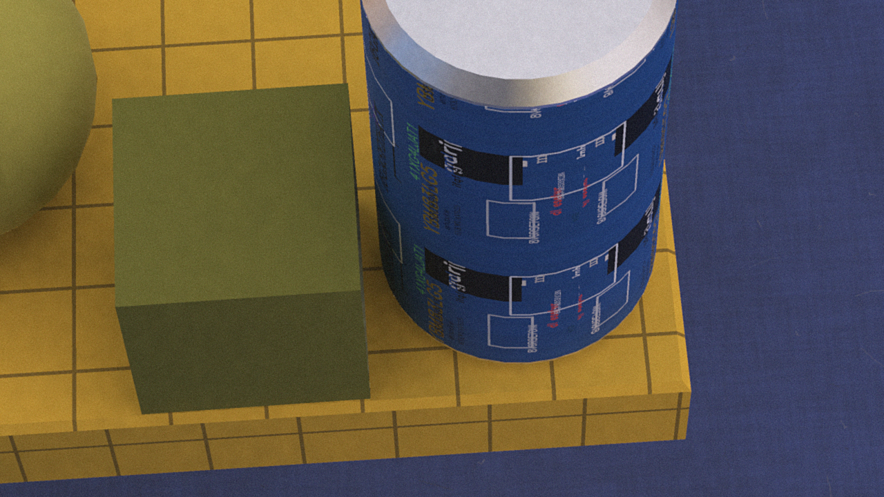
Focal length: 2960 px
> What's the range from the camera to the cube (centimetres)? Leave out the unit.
65.3
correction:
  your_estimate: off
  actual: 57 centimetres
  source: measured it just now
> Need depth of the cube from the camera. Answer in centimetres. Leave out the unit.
57
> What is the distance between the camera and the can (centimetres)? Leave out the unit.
53.6
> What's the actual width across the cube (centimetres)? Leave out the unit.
4.7
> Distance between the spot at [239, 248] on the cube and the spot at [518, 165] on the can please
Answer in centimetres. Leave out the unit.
6.5
